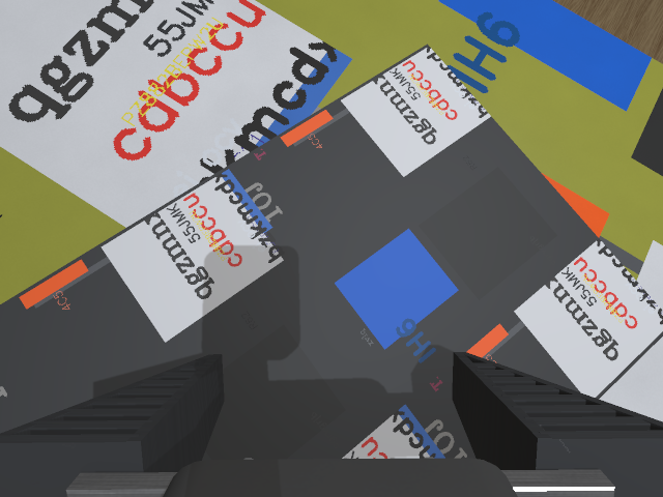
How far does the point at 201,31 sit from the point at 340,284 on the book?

5.9in

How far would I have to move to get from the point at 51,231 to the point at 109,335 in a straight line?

2.4in

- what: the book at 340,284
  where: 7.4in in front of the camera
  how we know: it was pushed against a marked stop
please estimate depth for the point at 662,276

8.9in

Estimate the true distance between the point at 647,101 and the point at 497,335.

6.7in

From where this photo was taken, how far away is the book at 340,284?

7.4in

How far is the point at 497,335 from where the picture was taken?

7.5in

